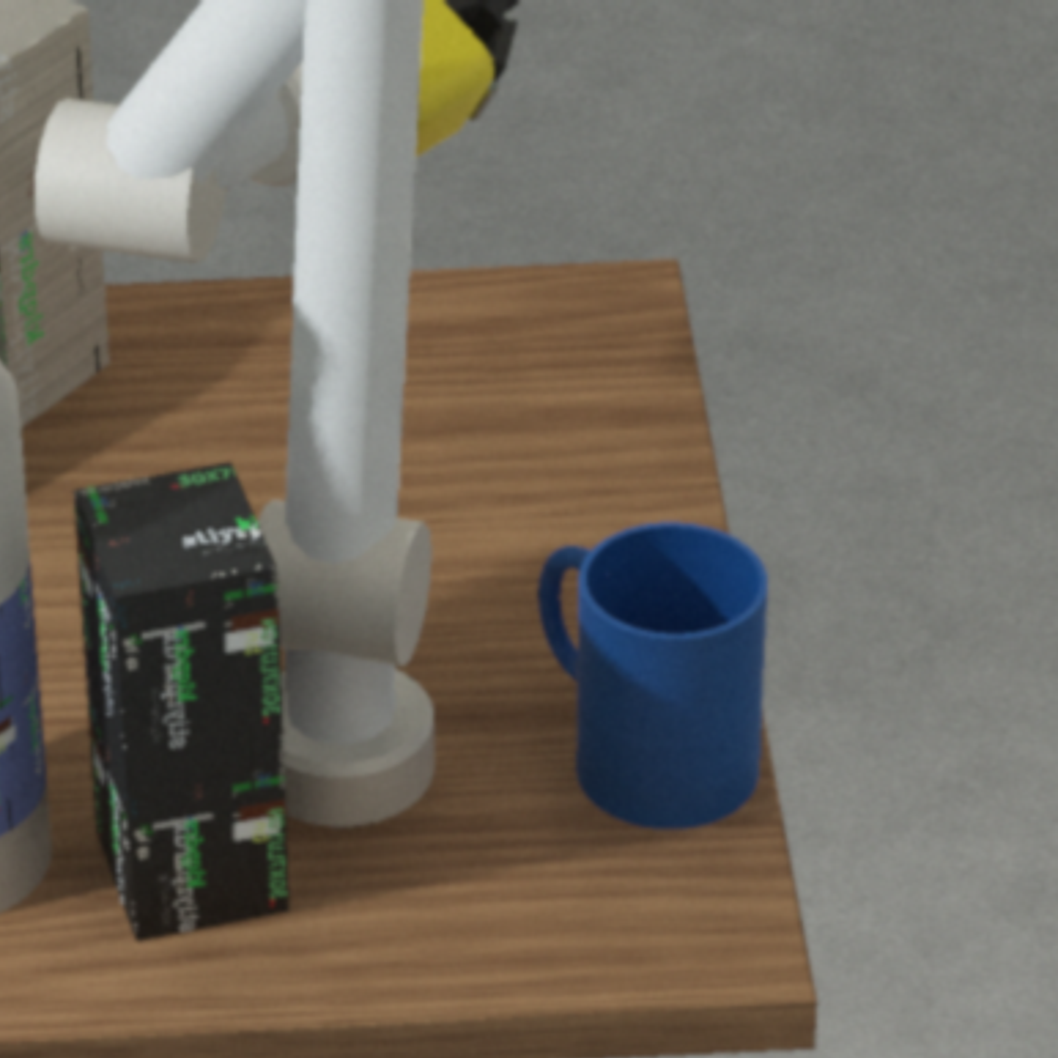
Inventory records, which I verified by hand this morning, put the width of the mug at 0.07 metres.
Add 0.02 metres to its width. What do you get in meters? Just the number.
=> 0.09
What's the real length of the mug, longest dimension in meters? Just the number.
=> 0.11
